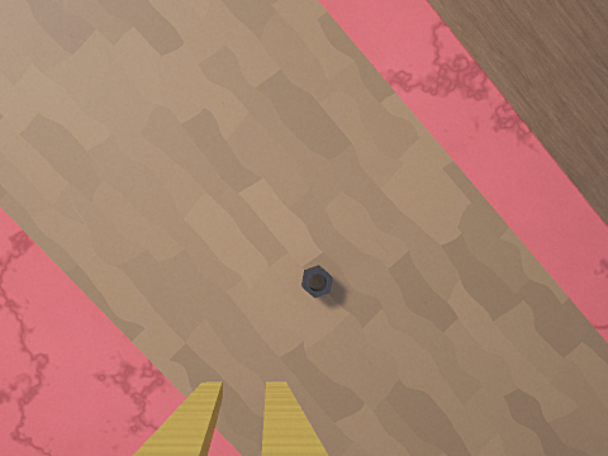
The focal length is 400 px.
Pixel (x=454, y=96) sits 24.3 centimeters from the camera.
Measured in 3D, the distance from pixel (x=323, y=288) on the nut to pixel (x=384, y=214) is 5.7 centimeters.
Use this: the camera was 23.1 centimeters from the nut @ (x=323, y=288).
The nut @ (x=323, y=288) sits 23.1 centimeters from the camera.
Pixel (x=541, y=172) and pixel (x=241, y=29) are 19.3 centimeters apart.
